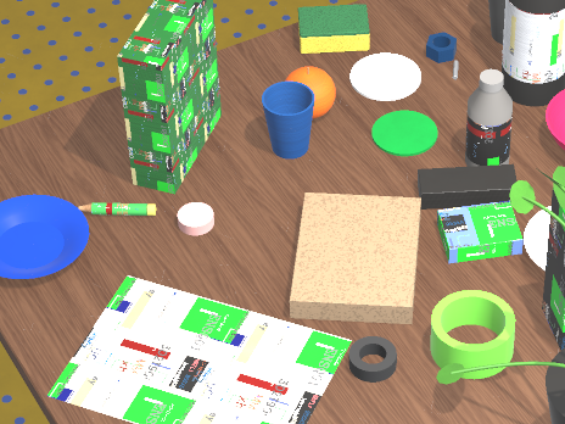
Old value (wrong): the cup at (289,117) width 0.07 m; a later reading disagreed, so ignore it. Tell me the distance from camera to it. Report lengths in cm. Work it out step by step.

Real span: about 5.8 cm
Edge pixels: (266, 120), (311, 120)
Span in the image = 311 - 266 = 45 px
Focal length: about 1930 px
Depth = focal length * real span / span in the image = 1930 * 5.8 / 45 = 248.8 cm
